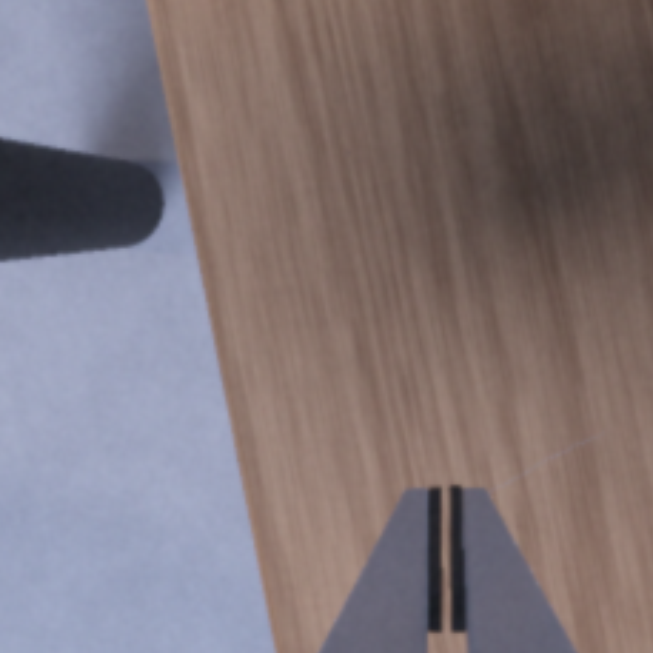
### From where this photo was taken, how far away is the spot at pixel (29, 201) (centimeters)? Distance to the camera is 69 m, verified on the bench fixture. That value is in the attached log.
About 69.2 cm, going by the photo. Is 69 m a typo?

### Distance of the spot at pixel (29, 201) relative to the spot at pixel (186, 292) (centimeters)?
About 36.7 cm, straight-line.

